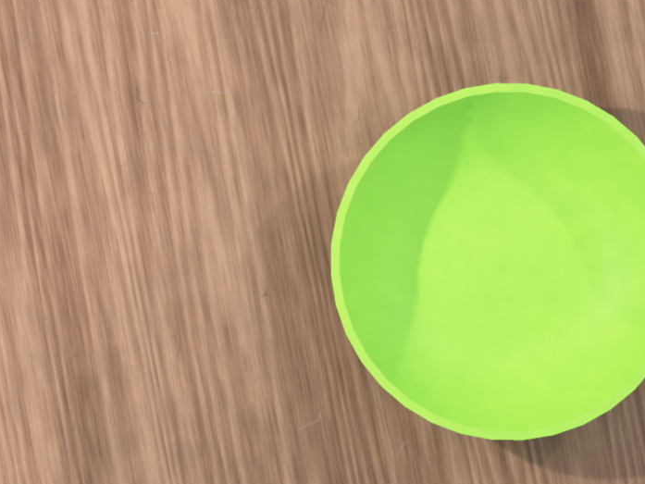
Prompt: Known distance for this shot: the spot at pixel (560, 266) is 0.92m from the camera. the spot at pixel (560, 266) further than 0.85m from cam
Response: yes

